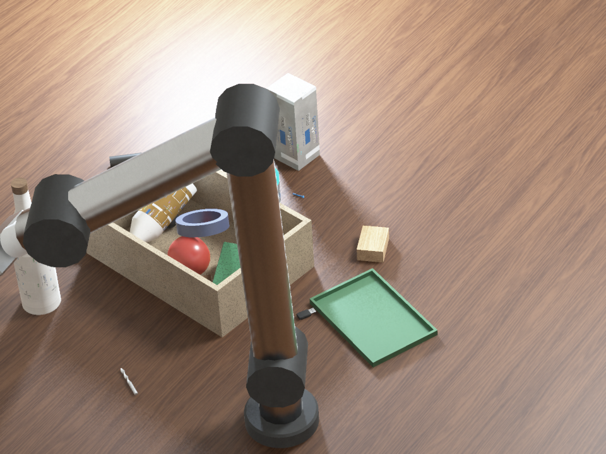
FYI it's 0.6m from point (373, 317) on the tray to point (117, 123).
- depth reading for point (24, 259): 2.6m
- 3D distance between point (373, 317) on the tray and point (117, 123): 0.6m
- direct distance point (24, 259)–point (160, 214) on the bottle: 0.2m
